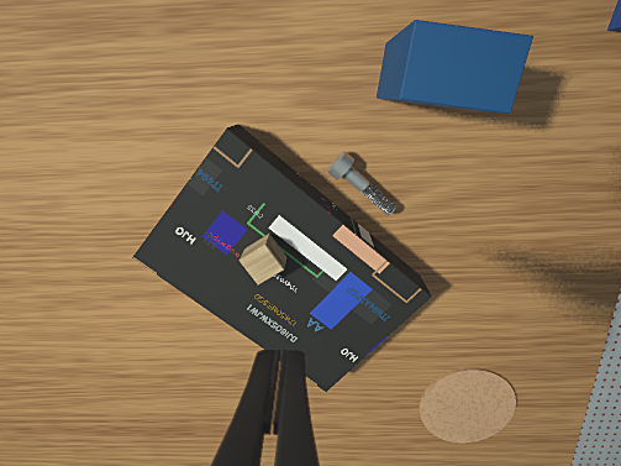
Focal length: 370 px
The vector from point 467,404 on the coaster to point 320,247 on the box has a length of 0.261 m.
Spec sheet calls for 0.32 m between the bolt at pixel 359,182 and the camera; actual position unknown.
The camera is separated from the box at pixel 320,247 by 0.306 m.
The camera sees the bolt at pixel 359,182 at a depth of 0.311 m.
